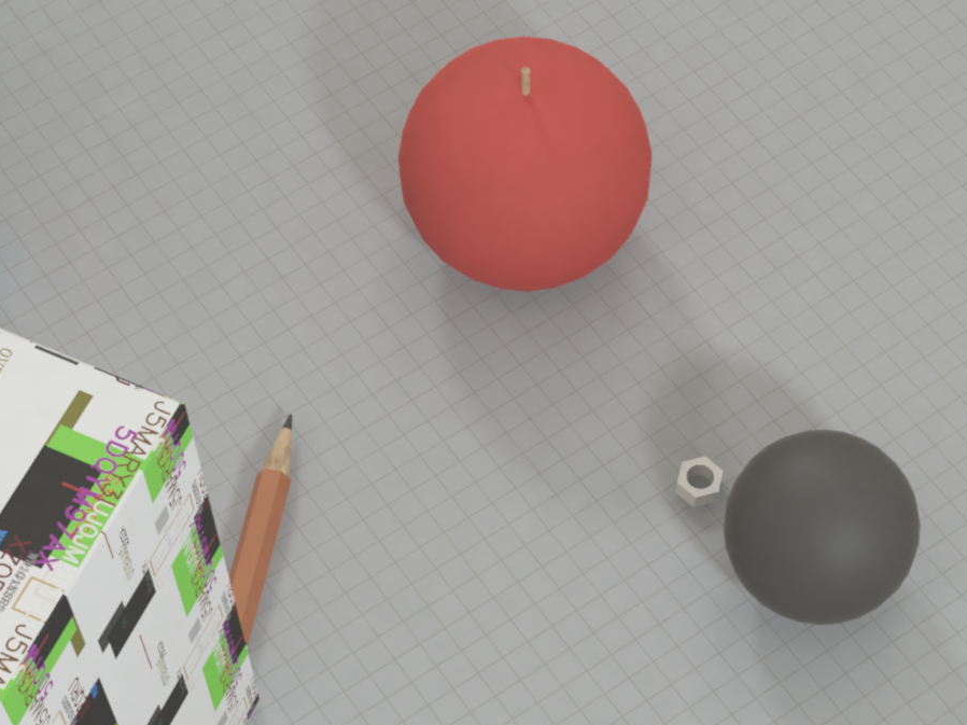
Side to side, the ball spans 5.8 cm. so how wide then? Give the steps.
Physical size ≈ 5.8 cm, as given
No estimate is needed, so the answer is 5.8 cm.
